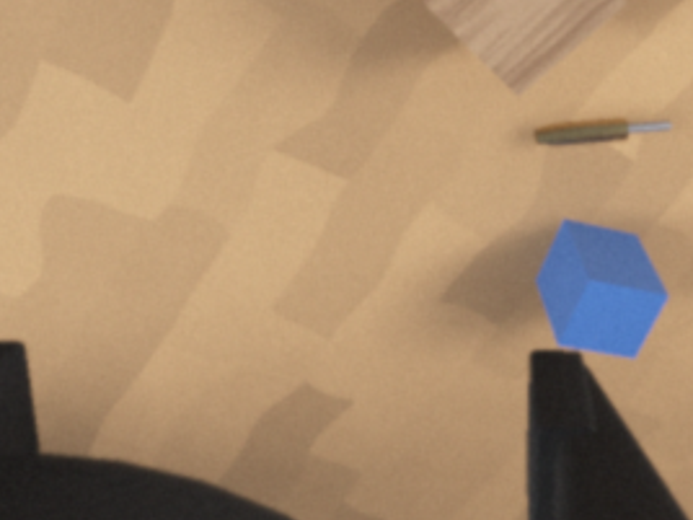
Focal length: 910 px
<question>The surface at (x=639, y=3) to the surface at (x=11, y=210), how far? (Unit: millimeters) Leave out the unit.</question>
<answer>237</answer>
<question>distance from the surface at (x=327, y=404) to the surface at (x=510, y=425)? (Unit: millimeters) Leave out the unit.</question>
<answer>87</answer>
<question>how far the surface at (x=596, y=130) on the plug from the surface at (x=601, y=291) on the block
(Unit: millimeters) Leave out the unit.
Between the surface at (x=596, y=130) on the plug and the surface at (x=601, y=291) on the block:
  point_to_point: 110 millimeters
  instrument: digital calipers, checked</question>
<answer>110</answer>
